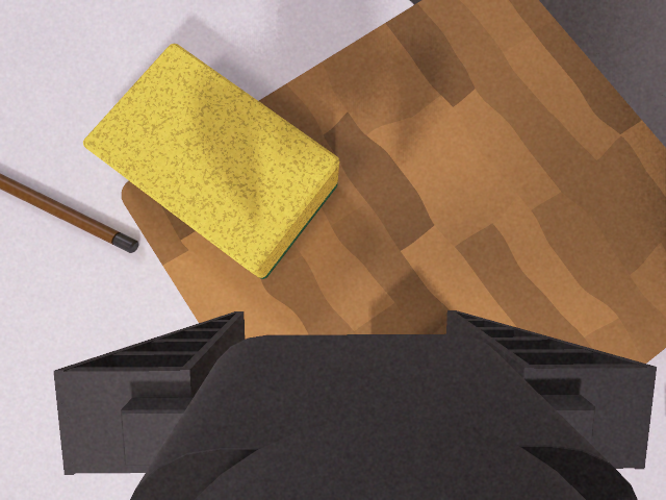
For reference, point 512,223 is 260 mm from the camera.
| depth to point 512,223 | 260 mm |
